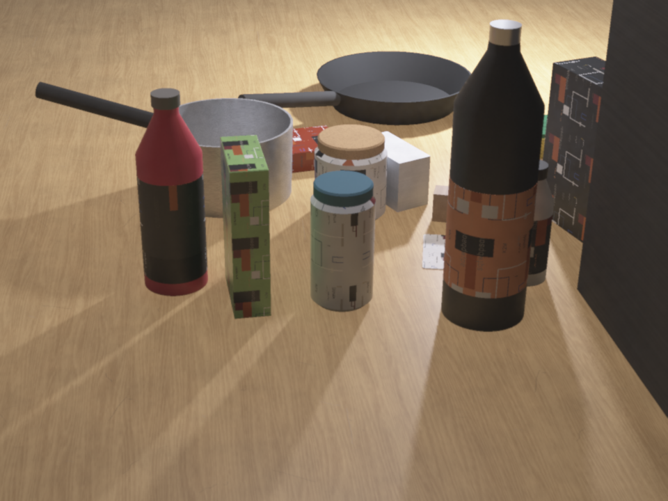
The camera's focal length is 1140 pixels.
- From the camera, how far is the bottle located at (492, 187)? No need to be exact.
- 110 cm.
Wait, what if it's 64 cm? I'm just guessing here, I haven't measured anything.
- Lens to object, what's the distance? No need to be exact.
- 110 cm.
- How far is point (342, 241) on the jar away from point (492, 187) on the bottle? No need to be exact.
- 17 cm.
